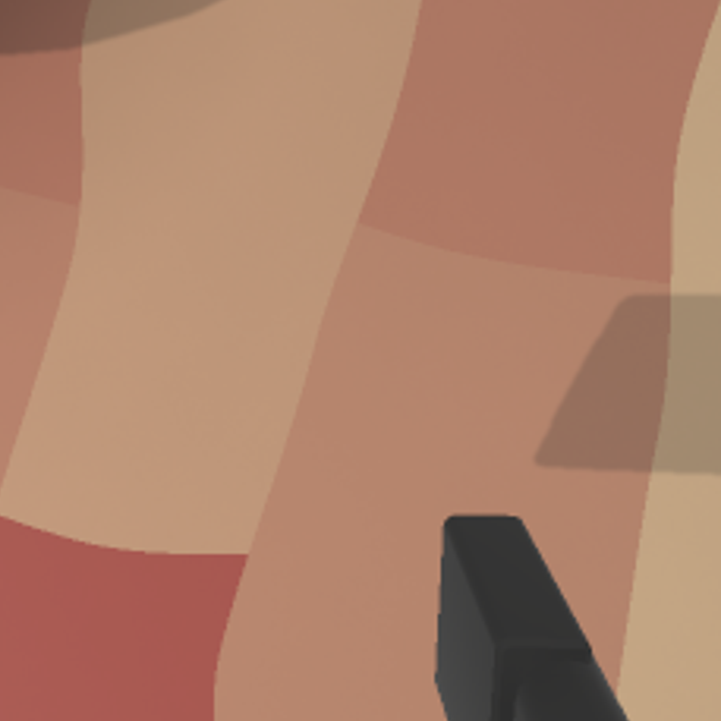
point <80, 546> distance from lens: 18 centimeters
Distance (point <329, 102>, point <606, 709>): 10.7 centimeters
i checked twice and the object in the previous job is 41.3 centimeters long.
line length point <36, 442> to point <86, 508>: 1.1 centimeters
